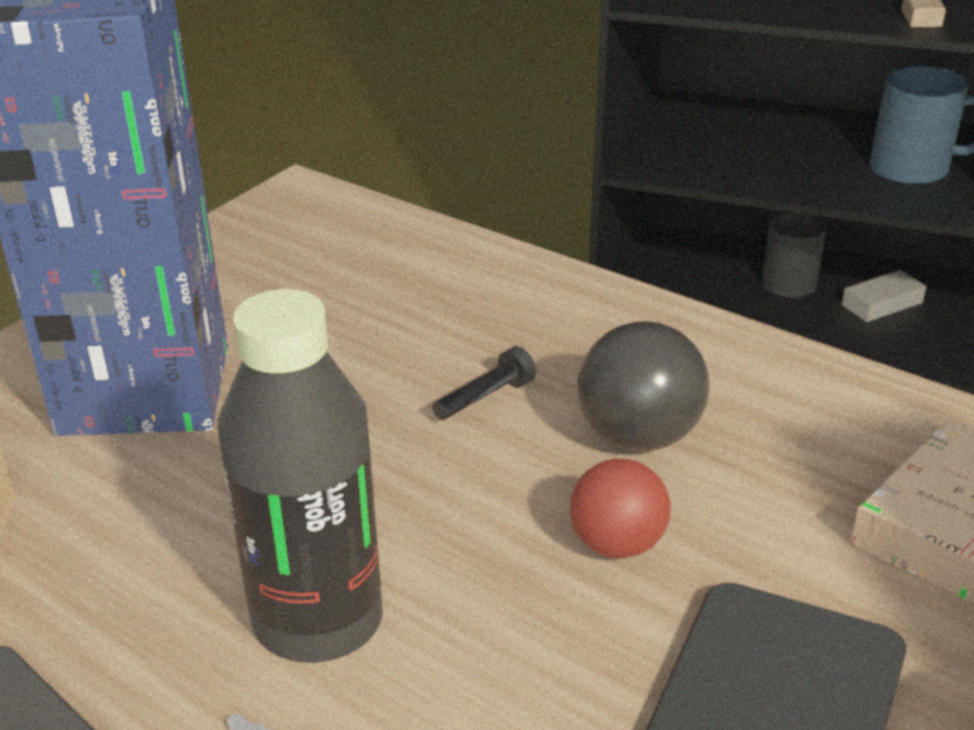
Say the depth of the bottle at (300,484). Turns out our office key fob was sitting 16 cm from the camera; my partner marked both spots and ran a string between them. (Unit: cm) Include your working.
Physical size ≈ 5.0 cm
Endpoints: (227, 487), (371, 464)
Size in pixels = √((371 − 227)² + (487 − 464)²) = 146 px
Focal length ≈ 1310 px
Distance from the camera = focal length × physical size / size in pixels = 1310 × 5.0 / 146 = 44.9 cm
